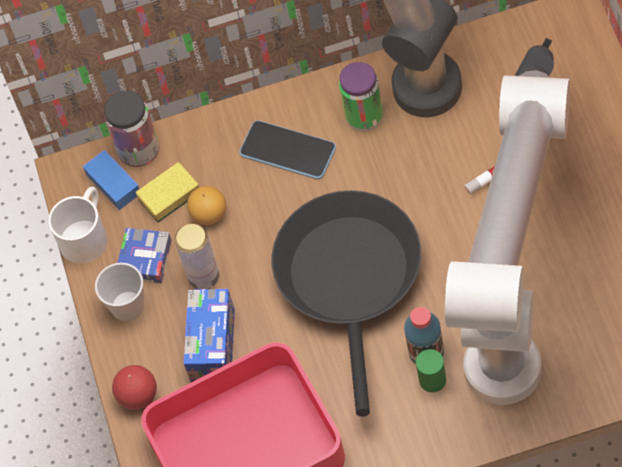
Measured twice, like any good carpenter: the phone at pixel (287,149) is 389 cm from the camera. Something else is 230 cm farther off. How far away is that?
619 cm
